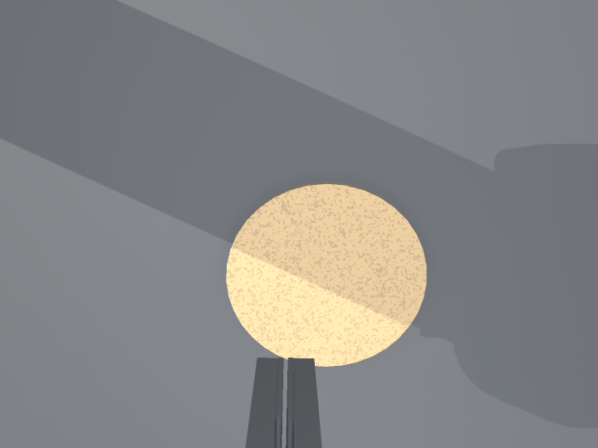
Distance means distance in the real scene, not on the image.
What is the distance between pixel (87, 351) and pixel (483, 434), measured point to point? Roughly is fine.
Close to 21 cm.
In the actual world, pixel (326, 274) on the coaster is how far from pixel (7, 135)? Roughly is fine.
Approximately 15 cm.
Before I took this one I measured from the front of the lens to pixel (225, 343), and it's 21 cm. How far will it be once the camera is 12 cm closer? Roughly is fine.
That would be 9 cm.
